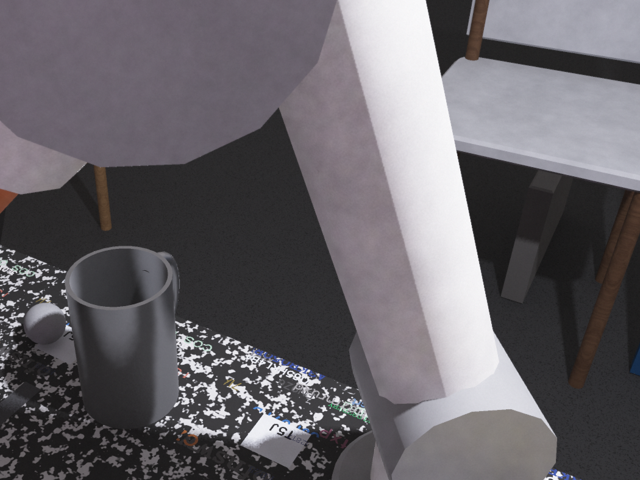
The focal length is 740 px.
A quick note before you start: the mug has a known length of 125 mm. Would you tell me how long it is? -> 125 mm
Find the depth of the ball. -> Approximately 565 mm
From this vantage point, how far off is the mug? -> Approximately 466 mm
